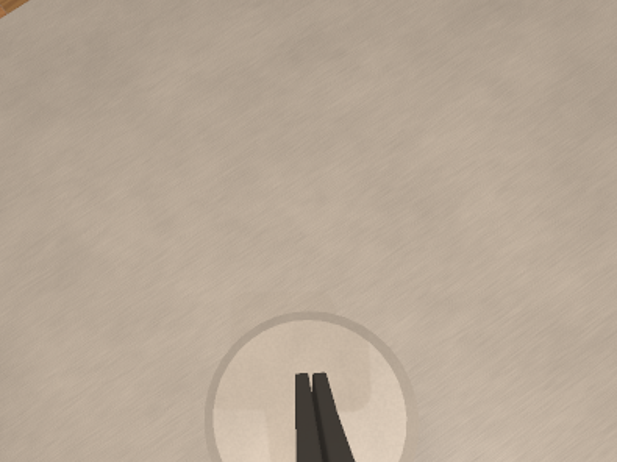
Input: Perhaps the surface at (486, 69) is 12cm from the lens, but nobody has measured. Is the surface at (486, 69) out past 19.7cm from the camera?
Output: yes
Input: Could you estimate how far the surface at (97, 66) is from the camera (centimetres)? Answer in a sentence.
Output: The distance between the lens and the surface at (97, 66) is 37.6cm.
